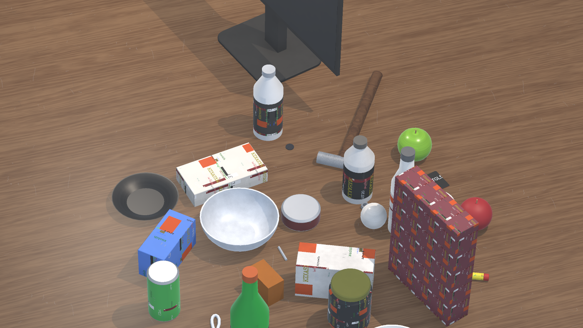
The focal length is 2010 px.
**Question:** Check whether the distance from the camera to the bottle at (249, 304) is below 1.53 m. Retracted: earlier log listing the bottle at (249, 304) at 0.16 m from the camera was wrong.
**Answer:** no

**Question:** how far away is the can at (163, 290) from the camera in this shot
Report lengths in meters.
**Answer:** Close to 4.07 m.

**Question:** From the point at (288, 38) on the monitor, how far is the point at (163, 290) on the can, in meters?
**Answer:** They're about 0.92 m apart.

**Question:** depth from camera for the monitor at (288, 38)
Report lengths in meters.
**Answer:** Maybe 4.75 m.

